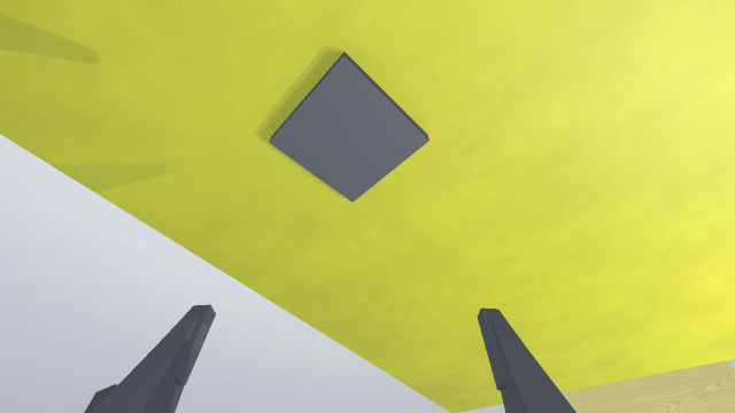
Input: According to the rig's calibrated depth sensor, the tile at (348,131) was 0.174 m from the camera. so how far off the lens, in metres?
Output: Depth: 0.174 m.
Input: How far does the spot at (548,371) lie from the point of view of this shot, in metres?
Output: The camera is 0.401 m from the spot at (548,371).
